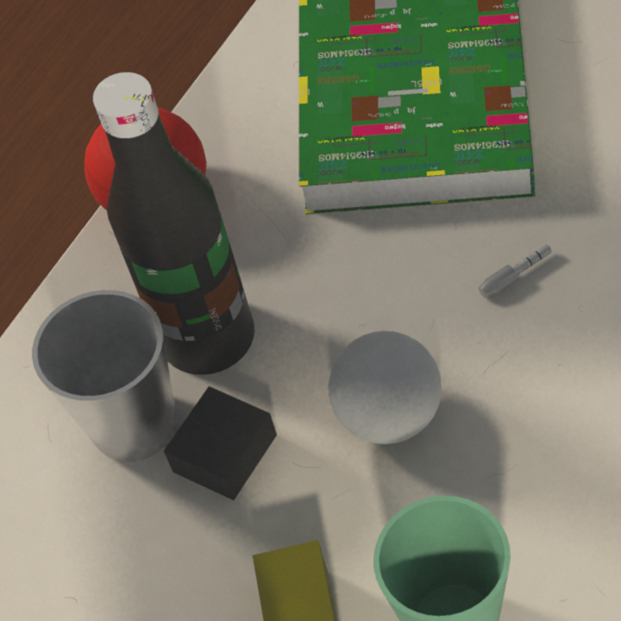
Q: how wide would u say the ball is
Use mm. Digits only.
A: 65
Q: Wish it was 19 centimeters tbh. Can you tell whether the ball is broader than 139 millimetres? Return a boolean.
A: False
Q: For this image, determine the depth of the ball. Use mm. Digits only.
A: 982
